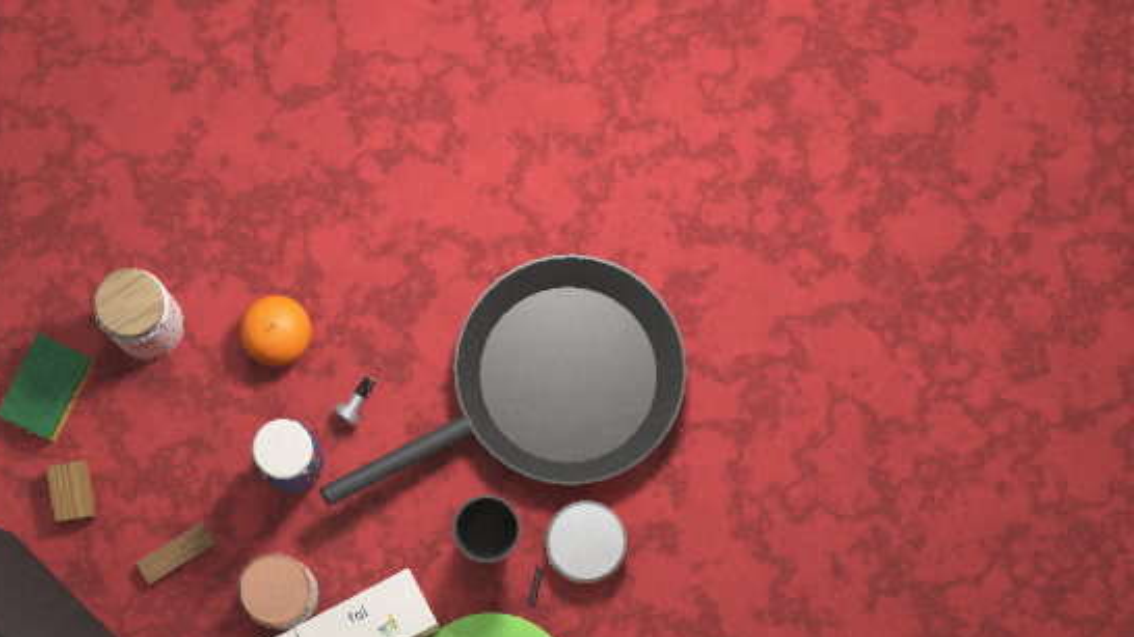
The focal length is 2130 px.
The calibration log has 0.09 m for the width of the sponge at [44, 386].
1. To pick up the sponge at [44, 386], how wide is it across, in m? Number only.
0.09
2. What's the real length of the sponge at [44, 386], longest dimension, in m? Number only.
0.13
